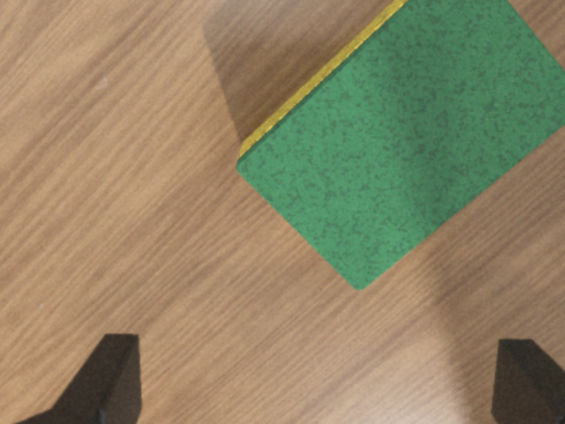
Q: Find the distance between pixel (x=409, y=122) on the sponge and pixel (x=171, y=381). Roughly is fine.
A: 15 centimetres
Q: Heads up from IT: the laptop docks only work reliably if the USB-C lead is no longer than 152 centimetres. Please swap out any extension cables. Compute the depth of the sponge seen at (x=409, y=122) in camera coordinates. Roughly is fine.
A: 19 centimetres
